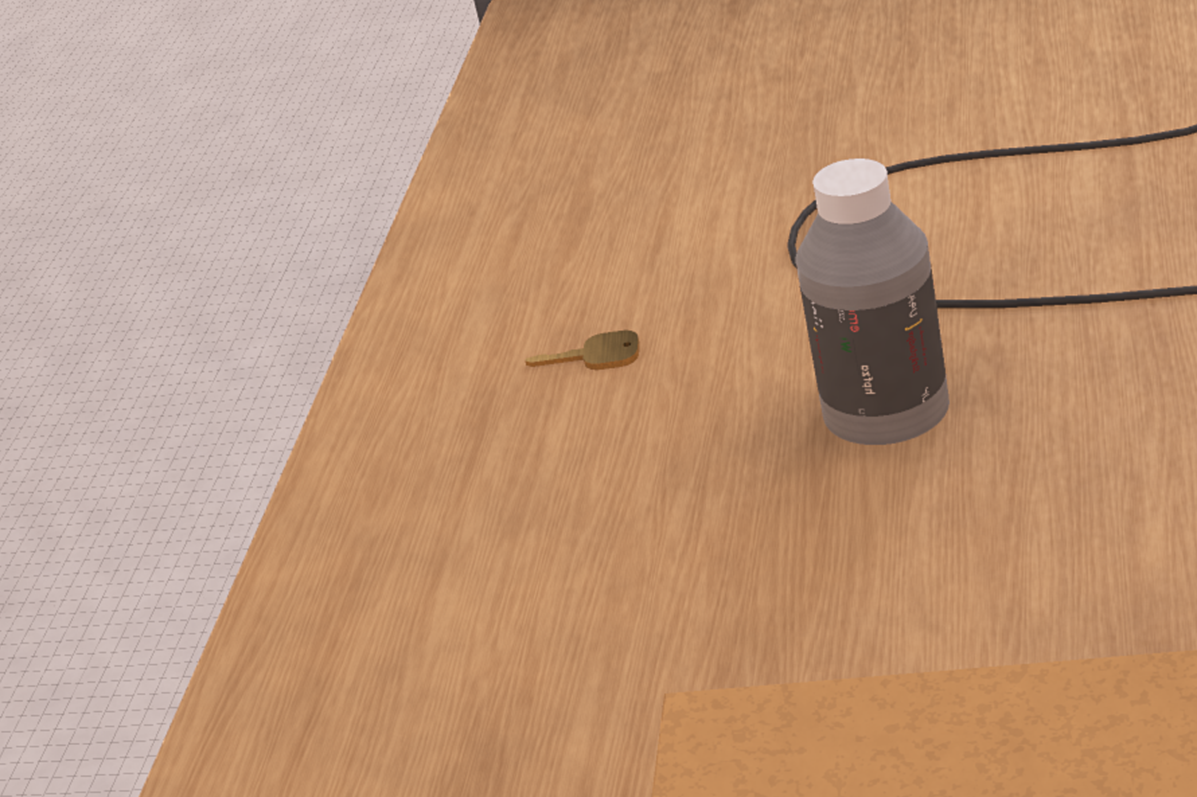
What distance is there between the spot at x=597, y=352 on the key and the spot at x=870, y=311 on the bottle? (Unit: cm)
17.5 cm

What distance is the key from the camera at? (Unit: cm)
103.7 cm

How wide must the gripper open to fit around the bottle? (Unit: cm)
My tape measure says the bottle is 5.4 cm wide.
5.4 cm

